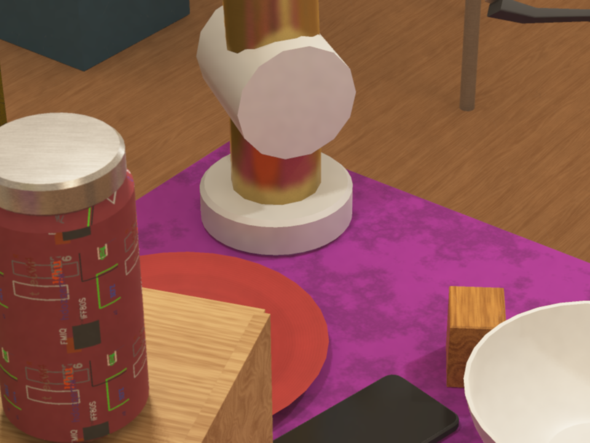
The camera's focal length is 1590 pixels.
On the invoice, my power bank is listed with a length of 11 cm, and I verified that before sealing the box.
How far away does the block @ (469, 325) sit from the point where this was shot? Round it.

Looks like 113 cm.

